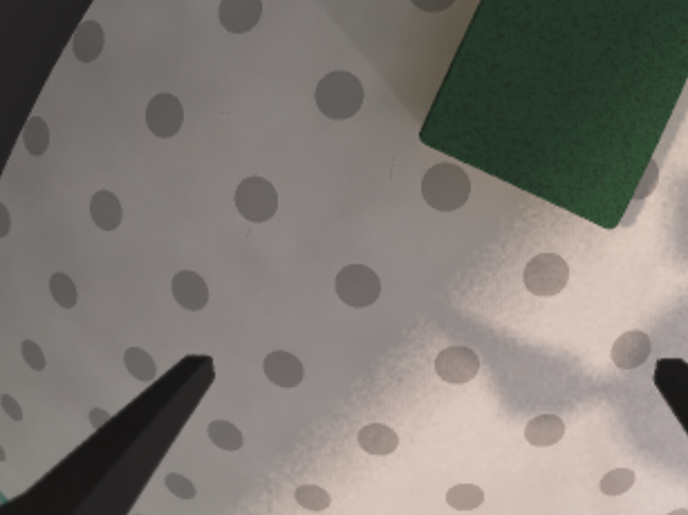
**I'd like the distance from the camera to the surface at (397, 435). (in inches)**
9.3 inches

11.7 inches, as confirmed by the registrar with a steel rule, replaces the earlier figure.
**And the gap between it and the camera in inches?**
11.7 inches

